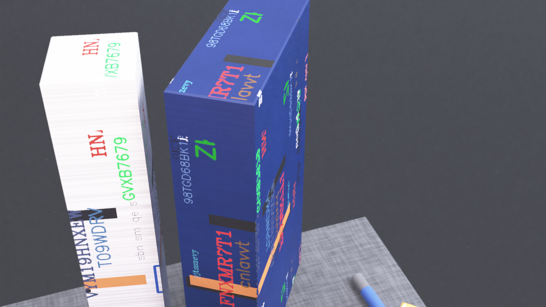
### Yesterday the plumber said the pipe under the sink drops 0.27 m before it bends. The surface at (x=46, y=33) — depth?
Roughly 2.658 m from the viewpoint.

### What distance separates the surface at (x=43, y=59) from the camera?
2.509 m or so.

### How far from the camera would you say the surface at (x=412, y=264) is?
That's 1.746 m.

